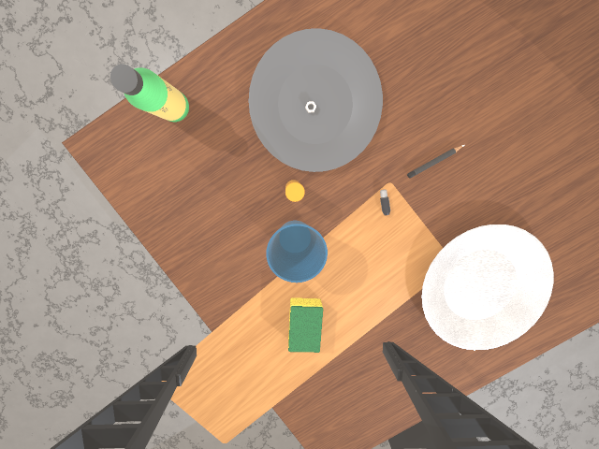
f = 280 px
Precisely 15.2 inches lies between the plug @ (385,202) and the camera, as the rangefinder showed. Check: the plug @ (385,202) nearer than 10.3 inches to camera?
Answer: No.
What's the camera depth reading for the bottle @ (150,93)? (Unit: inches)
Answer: 10.8 inches.
